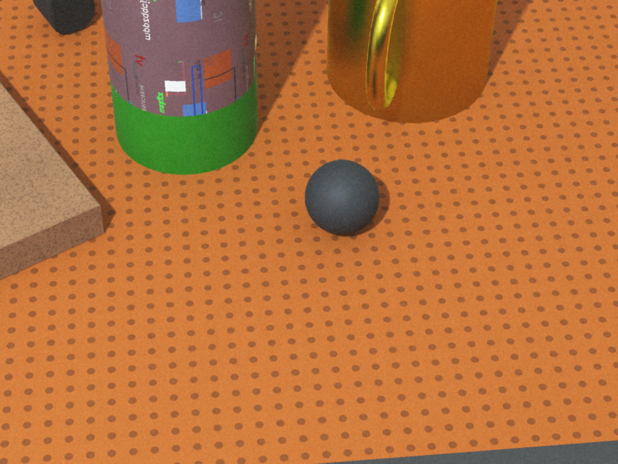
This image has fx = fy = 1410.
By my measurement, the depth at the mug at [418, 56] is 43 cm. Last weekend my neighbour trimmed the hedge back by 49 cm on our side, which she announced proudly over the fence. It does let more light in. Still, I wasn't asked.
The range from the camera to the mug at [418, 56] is 43 cm.
